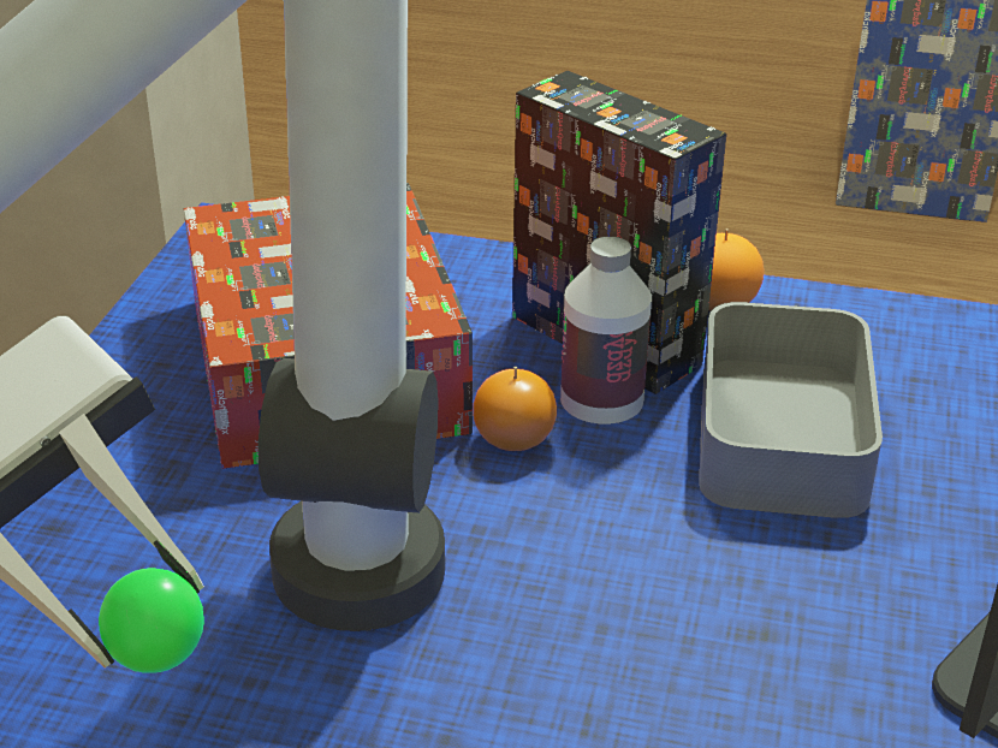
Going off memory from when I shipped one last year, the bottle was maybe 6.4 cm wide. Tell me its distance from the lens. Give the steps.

Physical span ≈ 6.5 cm
Edge pixels: (563, 327), (649, 333)
Span in the image = √((649 − 563)² + (333 − 327)²) = 86 px
Focal length ≈ 1550 px
Distance from the camera = focal length × physical span / span in the image = 1550 × 6.5 / 86 = 117.2 cm
